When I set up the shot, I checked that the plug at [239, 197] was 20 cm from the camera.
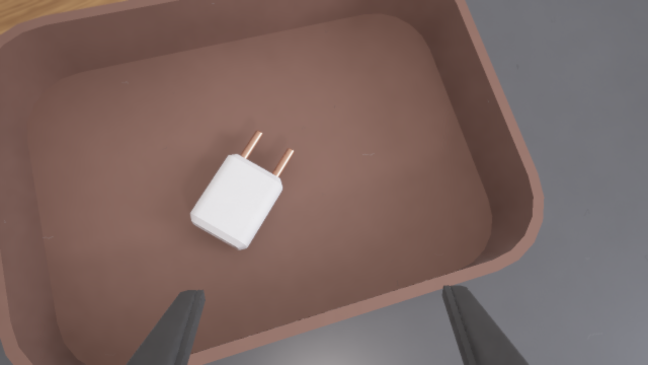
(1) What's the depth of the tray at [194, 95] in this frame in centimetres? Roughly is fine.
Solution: 22 cm
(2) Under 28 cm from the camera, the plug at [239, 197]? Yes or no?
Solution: Yes
